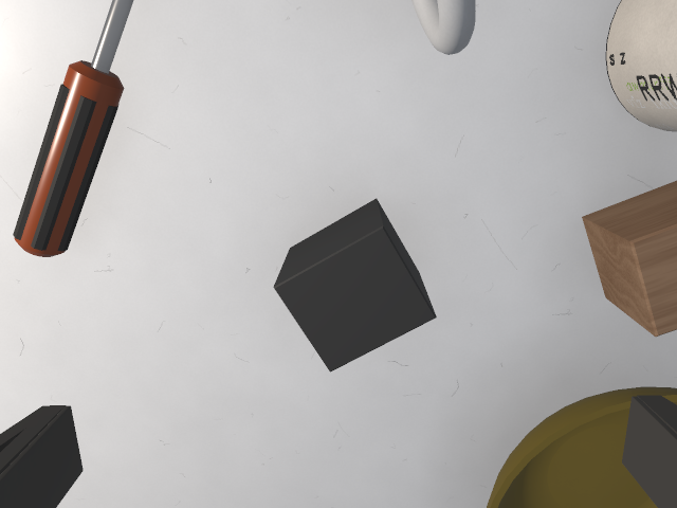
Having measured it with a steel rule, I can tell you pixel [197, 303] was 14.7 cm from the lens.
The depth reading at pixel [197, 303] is 14.7 cm.
